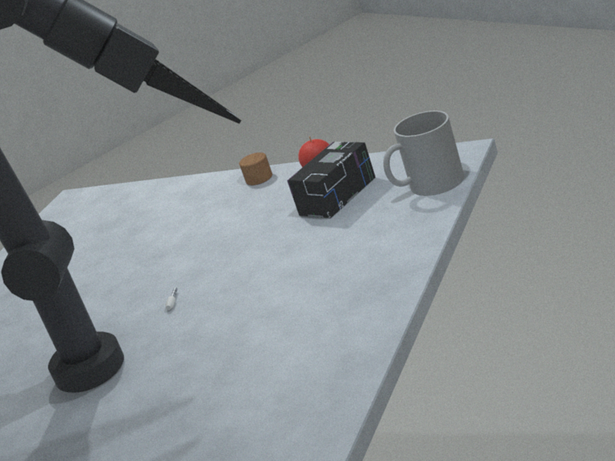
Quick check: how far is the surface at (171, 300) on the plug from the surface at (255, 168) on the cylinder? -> The 3D distance between the surface at (171, 300) on the plug and the surface at (255, 168) on the cylinder comes to 0.4m.
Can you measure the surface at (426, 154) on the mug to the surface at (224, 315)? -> Straight-line distance, the surface at (426, 154) on the mug to the surface at (224, 315): 0.4m.
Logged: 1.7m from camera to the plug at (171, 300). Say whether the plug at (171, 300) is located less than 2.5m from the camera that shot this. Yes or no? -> Yes
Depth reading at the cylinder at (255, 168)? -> Along the camera's viewing axis, the cylinder at (255, 168) is 2m out.
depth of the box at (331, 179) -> The camera sees the box at (331, 179) at a depth of 1.8m.
